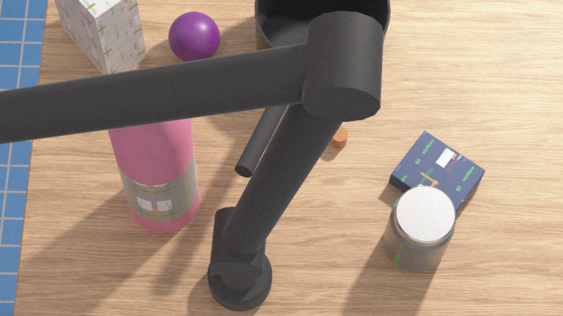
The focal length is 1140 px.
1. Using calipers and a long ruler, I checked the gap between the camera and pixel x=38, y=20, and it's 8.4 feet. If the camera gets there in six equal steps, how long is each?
1.4 feet
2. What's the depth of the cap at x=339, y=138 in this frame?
4.7 feet
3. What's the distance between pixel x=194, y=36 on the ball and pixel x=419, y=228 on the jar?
1.3 feet
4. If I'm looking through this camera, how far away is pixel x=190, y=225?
4.6 feet
